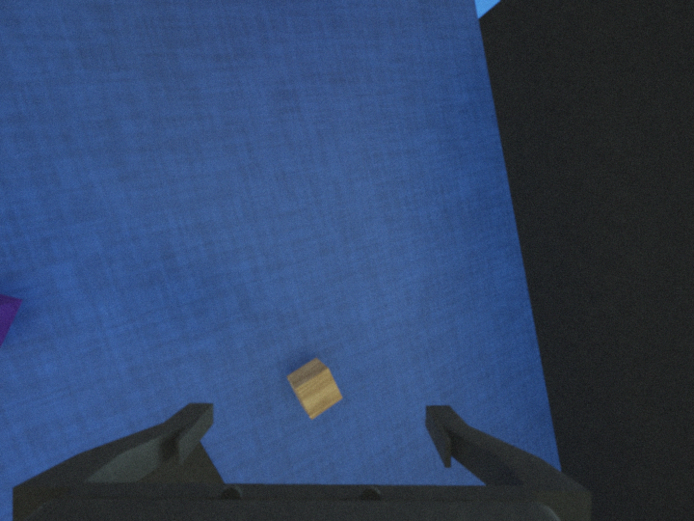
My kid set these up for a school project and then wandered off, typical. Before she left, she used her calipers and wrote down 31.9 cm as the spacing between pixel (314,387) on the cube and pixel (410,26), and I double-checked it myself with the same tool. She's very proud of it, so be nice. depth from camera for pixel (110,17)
21.4 cm
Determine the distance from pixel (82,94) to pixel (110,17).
5.3 cm
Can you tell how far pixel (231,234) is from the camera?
24.6 cm
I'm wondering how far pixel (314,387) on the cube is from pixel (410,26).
31.9 cm
